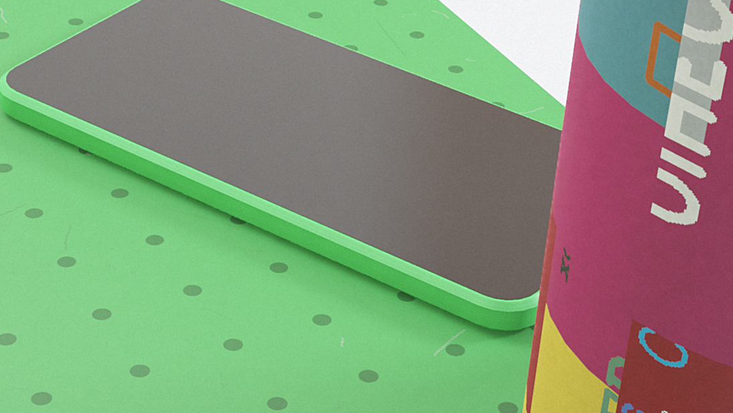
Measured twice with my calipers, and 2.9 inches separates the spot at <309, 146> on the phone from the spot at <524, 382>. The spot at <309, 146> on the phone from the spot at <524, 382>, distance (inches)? 2.9 inches.
